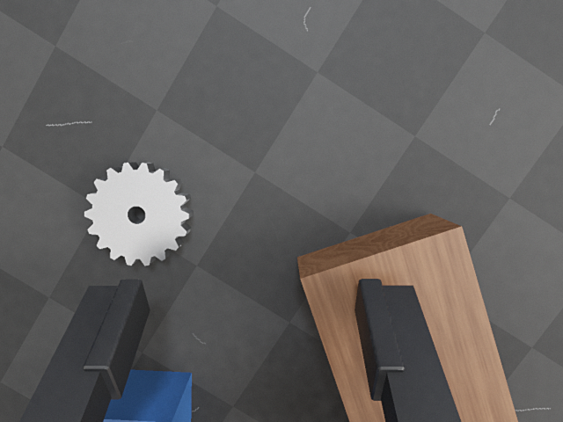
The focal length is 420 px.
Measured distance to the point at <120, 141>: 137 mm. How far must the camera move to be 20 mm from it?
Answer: That comes to 117 mm.
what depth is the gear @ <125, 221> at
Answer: Depth: 133 mm.
